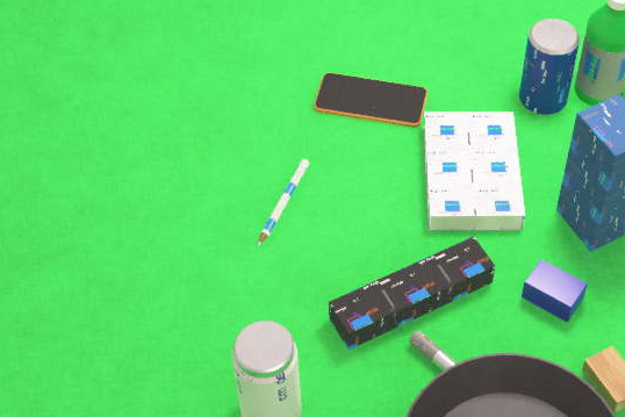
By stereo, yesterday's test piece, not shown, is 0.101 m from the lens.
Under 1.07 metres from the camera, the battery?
no
